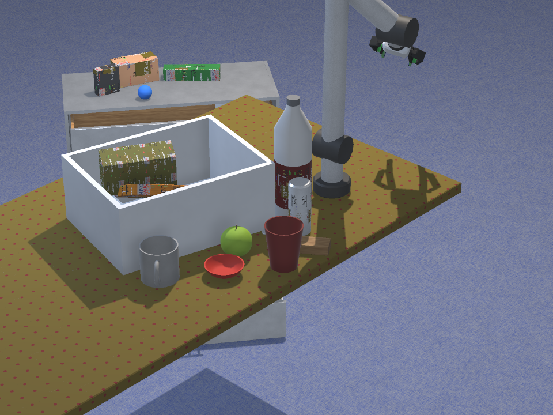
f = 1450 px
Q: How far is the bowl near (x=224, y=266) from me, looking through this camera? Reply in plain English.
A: Depth: 10.7 feet.
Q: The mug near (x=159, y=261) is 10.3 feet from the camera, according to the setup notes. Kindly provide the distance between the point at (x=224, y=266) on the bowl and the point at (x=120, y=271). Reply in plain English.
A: I get 0.8 feet.
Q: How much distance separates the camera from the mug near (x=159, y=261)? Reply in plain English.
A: The camera is 10.3 feet from the mug near (x=159, y=261).
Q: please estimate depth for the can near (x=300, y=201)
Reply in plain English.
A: 10.9 feet.
